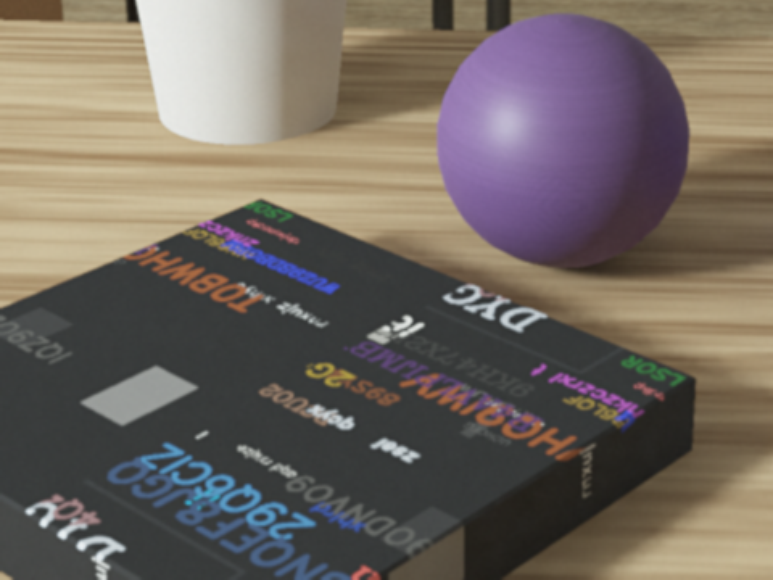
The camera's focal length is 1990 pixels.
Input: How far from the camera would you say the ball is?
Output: ~49.1 cm.
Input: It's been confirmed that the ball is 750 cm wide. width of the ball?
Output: Roughly 6.5 cm. The 750 cm figure must have the wrong number or unit.
